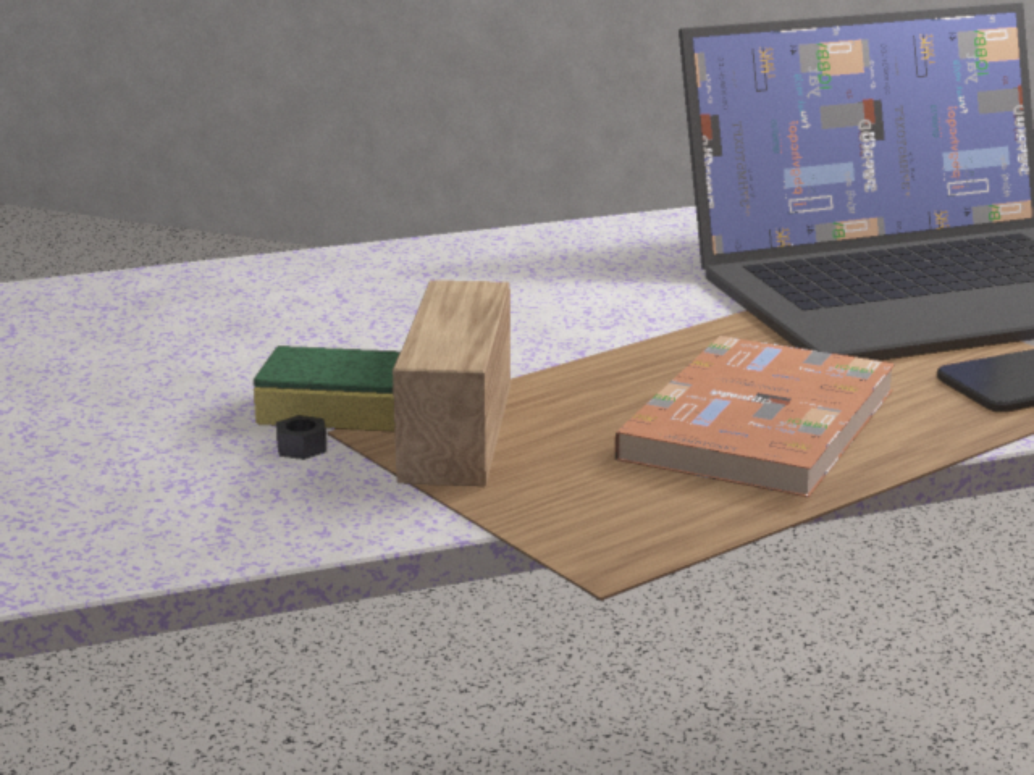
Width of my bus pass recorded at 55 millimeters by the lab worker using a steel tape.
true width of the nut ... 32 millimeters
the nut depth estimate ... 1223 millimeters
